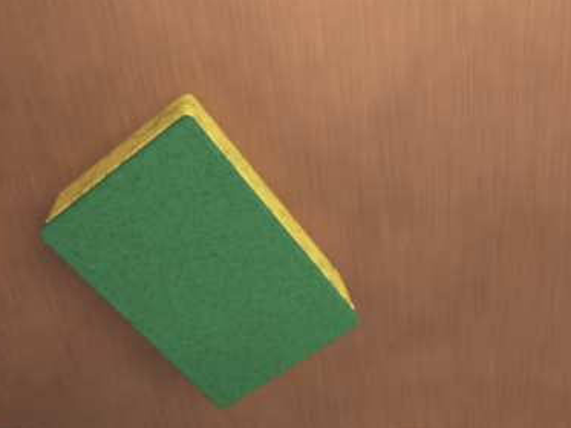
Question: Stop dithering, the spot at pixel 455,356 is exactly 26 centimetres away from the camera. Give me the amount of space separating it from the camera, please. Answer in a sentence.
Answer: I'll go with the given 26 centimetres.

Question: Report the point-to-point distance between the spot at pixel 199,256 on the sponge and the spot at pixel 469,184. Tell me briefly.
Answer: 10.4 centimetres

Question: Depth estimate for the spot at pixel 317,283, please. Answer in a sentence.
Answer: It's 19.6 centimetres away.

